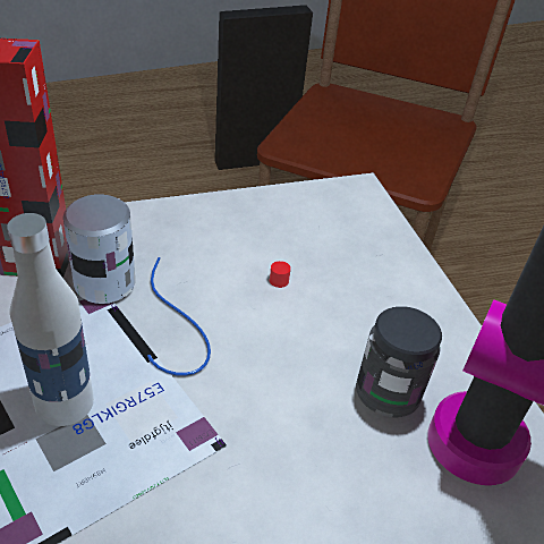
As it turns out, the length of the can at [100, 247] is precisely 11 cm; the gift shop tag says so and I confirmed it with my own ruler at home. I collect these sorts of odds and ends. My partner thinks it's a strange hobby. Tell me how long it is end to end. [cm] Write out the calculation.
Physical size = 11.0 cm, as given
There's nothing to calculate: the length is 11.0 cm.
